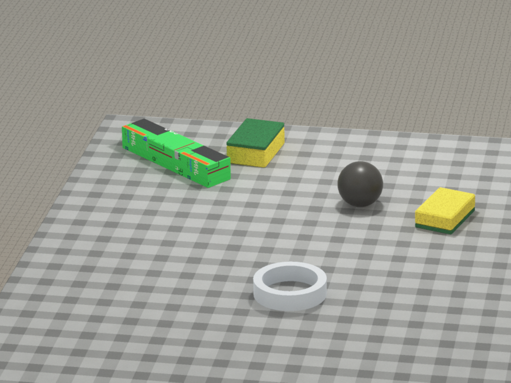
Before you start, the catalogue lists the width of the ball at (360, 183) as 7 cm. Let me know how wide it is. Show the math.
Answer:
Real size = 7.0 cm (as stated)
No estimate is needed, so the answer is 7.0 cm.
